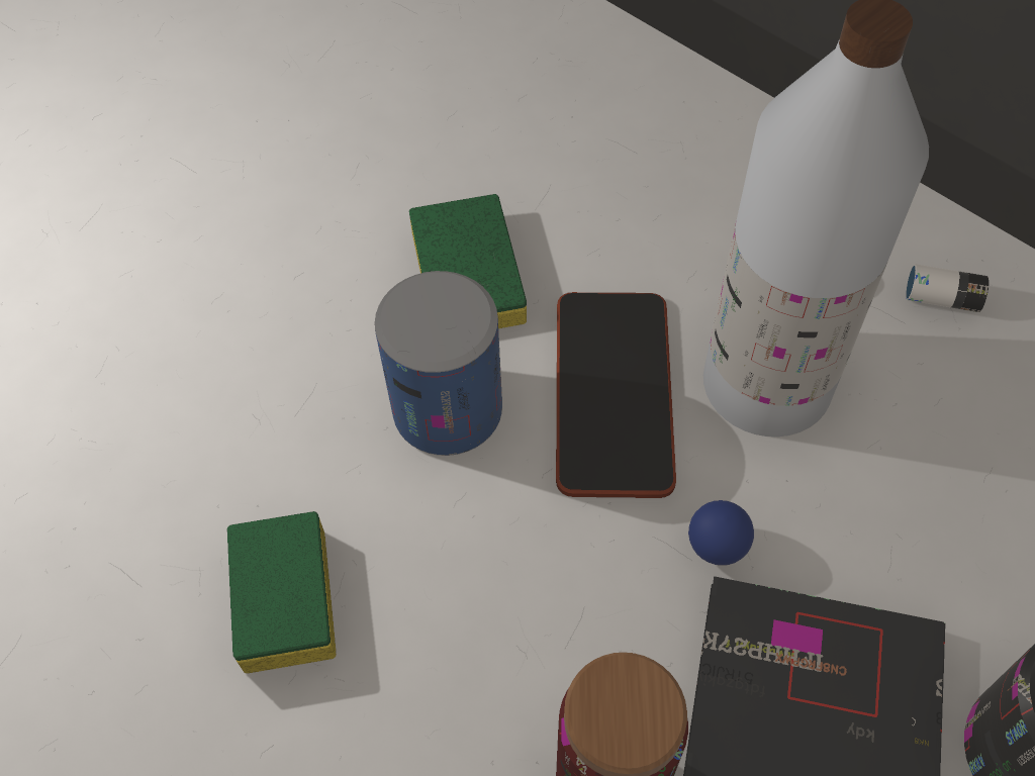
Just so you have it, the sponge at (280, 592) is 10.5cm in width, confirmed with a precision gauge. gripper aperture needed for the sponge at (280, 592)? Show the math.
Real size: about 10.5 cm (from the question)
No estimate is needed, so the answer is 10.5 cm.
